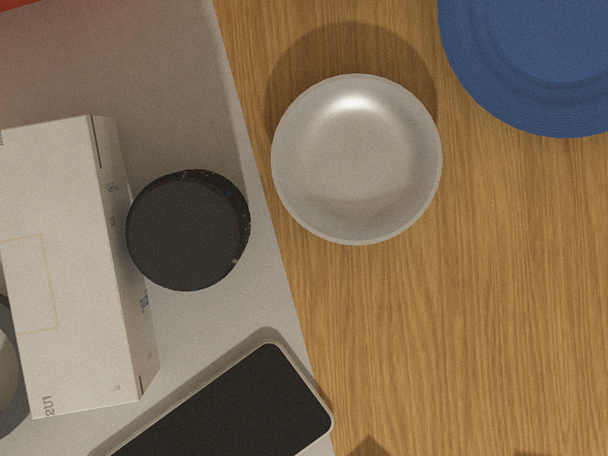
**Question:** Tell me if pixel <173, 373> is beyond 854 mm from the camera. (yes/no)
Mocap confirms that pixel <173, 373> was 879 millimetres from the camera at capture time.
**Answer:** Yes

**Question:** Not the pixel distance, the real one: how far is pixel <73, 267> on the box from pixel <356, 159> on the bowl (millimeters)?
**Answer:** It comes to 222 mm.

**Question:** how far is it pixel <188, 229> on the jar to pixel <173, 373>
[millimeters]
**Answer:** 154 mm

